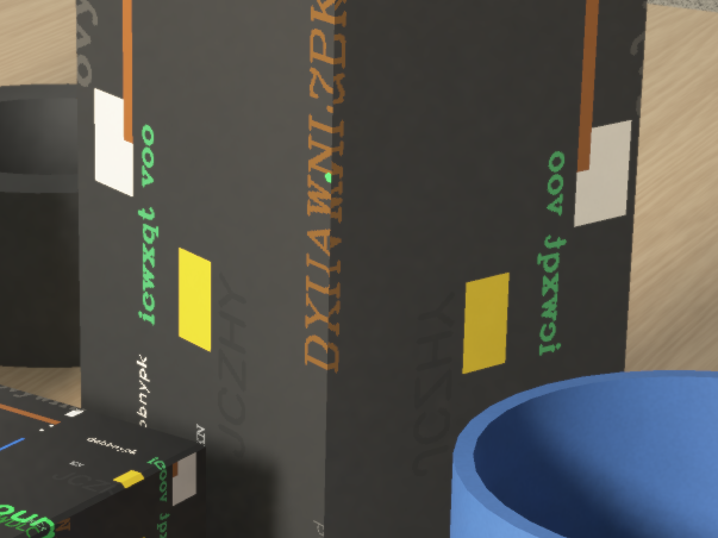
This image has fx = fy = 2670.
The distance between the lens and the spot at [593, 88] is 47.7 centimetres.
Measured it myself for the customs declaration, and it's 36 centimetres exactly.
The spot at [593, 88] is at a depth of 36 centimetres.
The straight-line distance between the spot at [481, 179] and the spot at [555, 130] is 1.4 centimetres.
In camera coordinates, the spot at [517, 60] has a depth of 35 centimetres.
